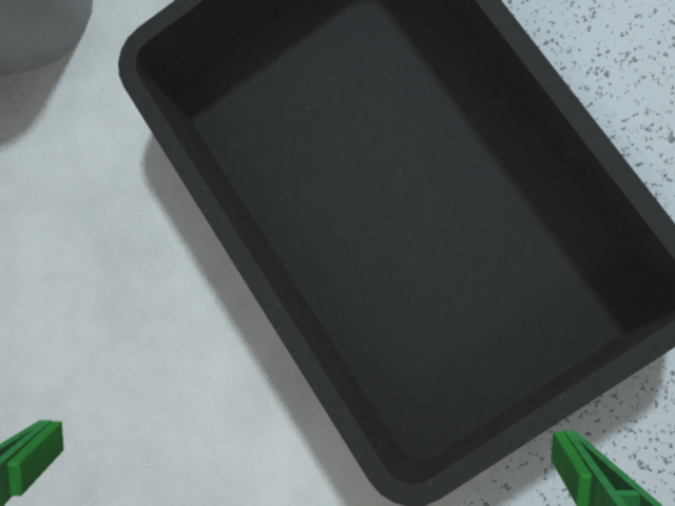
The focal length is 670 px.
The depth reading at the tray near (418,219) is 291mm.
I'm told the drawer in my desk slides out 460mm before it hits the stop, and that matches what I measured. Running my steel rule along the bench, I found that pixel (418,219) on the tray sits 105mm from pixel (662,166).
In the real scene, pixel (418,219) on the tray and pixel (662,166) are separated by 105mm, point to point.
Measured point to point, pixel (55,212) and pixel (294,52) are 139mm apart.
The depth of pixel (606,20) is 288mm.
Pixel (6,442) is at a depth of 126mm.
